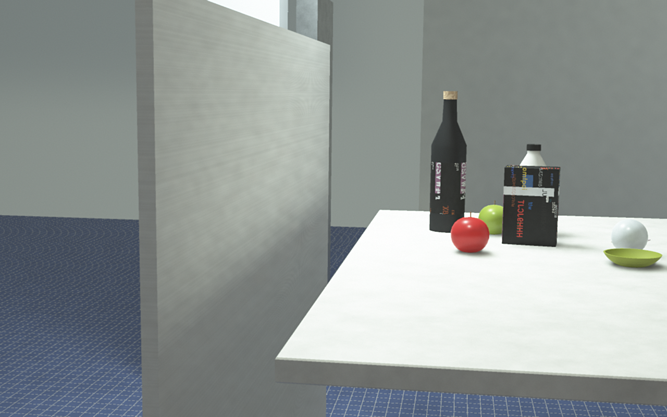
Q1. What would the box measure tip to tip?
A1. 16 cm

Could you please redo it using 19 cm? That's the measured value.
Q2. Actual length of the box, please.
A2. 19 cm

